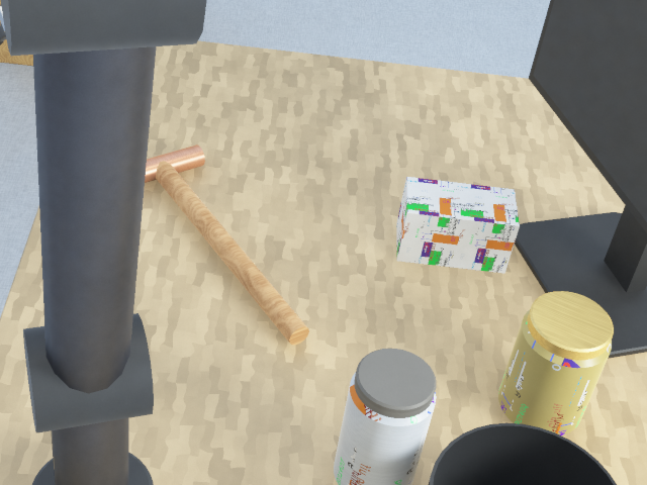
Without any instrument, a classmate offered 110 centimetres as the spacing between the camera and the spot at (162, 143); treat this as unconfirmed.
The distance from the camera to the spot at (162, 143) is 138 centimetres.
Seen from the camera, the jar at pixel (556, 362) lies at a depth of 102 centimetres.
